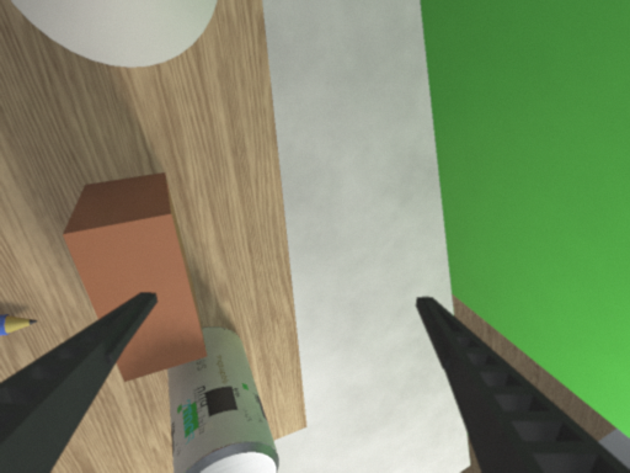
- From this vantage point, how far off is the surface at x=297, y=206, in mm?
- 305 mm
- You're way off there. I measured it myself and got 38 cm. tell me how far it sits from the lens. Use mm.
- 380 mm
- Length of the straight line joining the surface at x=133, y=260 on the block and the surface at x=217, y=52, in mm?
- 175 mm
